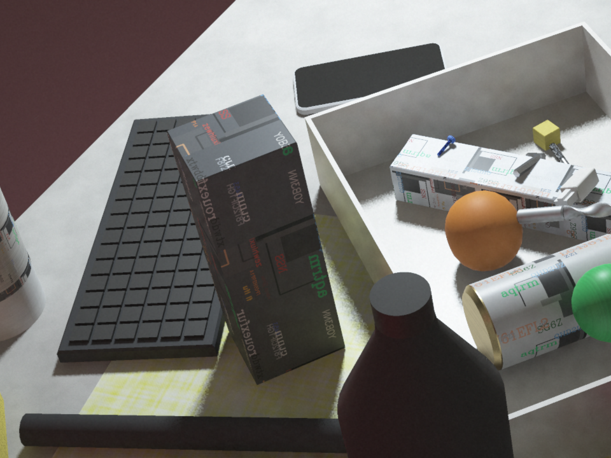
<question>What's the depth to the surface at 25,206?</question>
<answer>248.1 cm</answer>
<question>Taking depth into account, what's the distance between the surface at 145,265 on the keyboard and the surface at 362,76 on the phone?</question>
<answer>30.2 cm</answer>
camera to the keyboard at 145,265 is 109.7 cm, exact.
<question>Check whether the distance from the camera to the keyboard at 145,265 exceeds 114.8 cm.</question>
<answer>nope</answer>
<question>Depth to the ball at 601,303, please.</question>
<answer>89 cm</answer>
